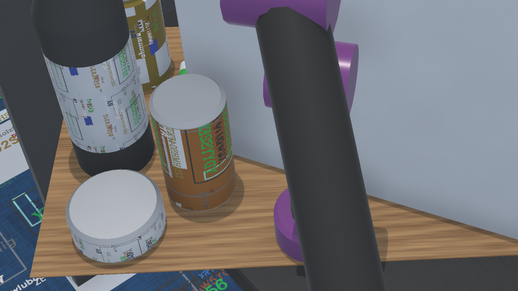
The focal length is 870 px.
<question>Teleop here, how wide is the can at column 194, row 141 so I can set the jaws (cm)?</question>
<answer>My estimate is 6.4 cm.</answer>
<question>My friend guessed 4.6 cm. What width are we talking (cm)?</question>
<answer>About 6.4 cm.</answer>
